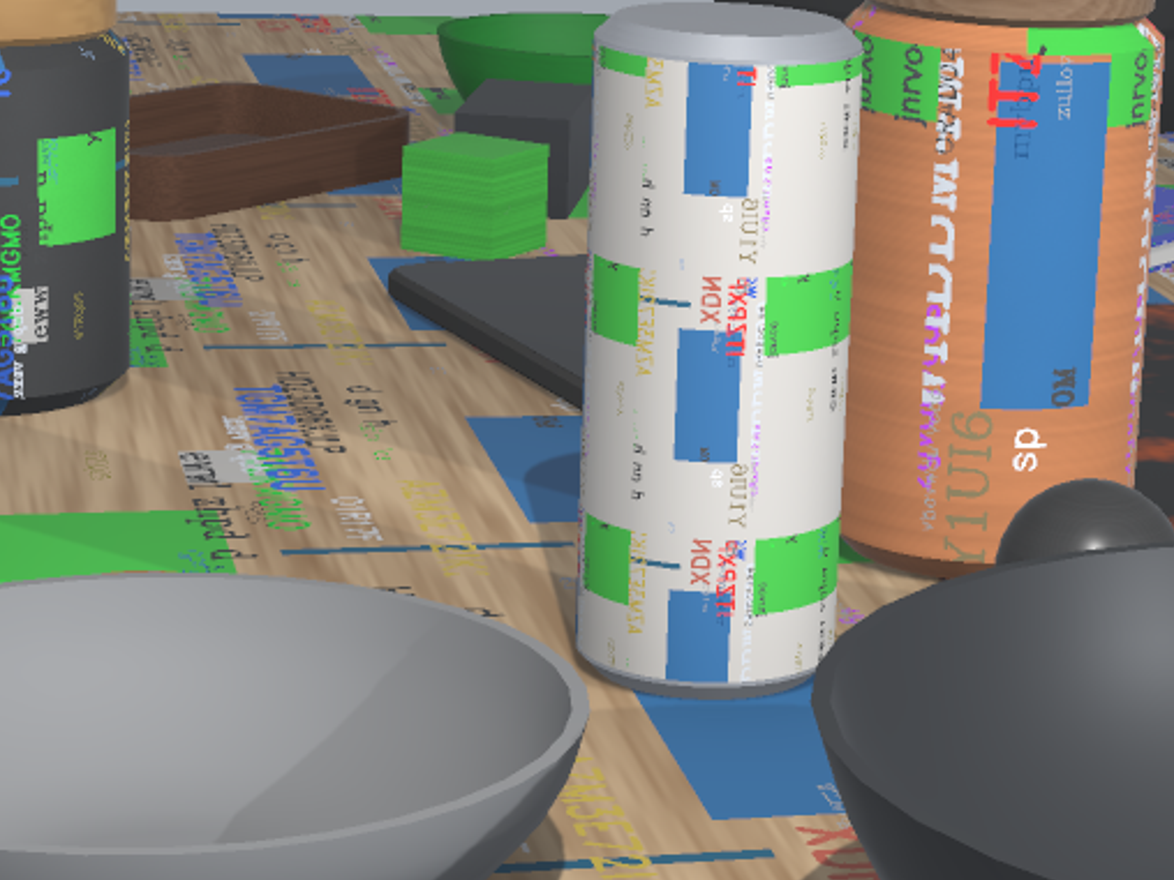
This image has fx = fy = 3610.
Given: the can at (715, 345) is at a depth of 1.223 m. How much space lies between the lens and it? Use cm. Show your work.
Distance ≈ 122.3 cm (as stated)
So the depth is 122.3 cm.
